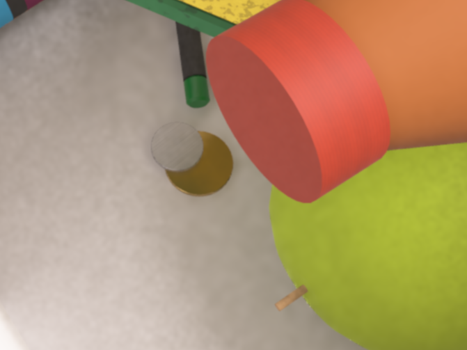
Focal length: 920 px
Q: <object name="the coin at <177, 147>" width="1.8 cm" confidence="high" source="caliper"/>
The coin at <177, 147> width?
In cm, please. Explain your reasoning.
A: Actual size ≈ 1.8 cm (from the question)
There's nothing to calculate: the width is 1.8 cm.
